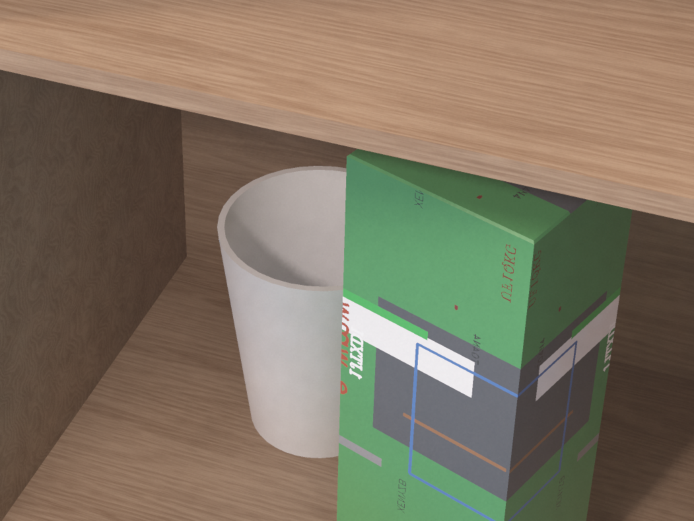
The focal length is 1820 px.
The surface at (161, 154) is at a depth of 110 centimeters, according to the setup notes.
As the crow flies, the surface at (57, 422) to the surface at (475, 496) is 28.9 centimeters.
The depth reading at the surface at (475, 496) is 86.2 centimeters.
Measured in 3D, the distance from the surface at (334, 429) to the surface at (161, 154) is 20.6 centimeters.
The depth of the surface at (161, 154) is 110 centimeters.
